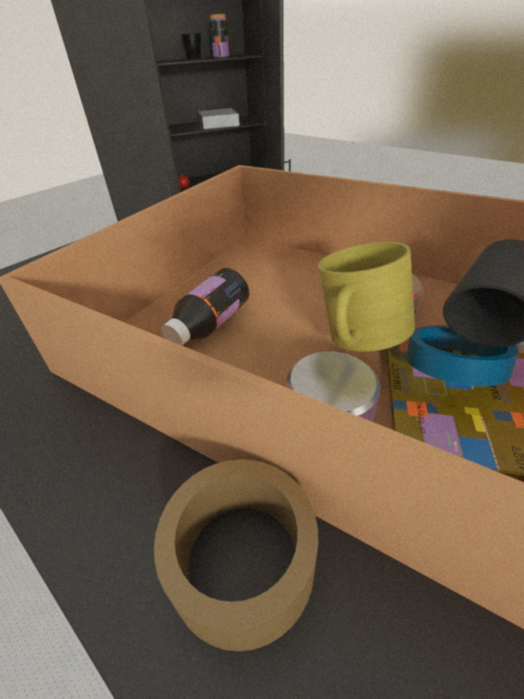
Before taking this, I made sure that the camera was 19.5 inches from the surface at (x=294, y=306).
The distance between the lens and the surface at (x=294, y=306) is 19.5 inches.
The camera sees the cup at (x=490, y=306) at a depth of 14.4 inches.
